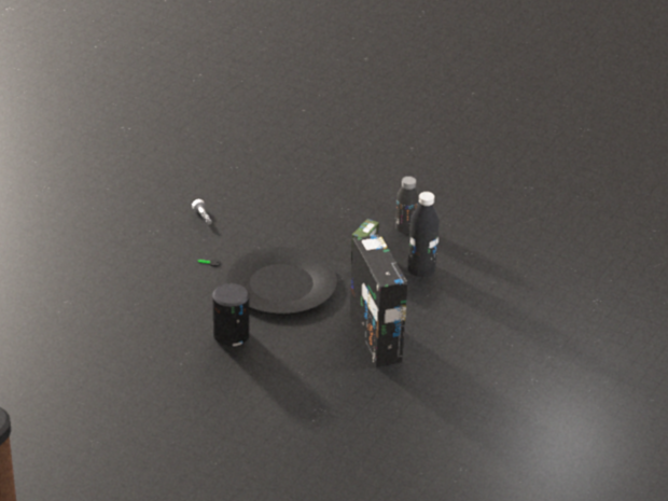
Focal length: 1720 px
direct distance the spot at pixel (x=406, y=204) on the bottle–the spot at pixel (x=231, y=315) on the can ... 0.55 m
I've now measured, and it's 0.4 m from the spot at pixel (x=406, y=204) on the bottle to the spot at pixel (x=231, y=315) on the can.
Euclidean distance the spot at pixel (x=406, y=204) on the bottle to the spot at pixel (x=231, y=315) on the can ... 0.4 m
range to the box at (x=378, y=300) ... 2.43 m
